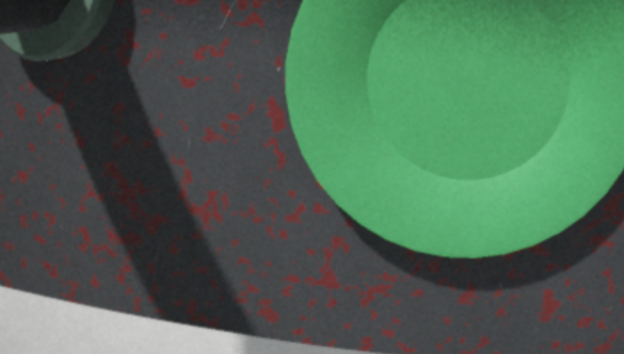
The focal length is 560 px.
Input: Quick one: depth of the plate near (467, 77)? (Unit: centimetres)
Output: 27.8 centimeters from the camera.
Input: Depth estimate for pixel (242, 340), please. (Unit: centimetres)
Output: Around 125.1 centimeters.
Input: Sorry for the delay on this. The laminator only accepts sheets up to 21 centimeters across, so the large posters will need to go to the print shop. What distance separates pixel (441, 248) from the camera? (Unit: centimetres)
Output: Its depth is about 29.4 centimeters.
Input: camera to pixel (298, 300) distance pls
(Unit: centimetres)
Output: Looks like 33.5 centimeters.
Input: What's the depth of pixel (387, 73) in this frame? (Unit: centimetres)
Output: Depth: 28.5 centimeters.
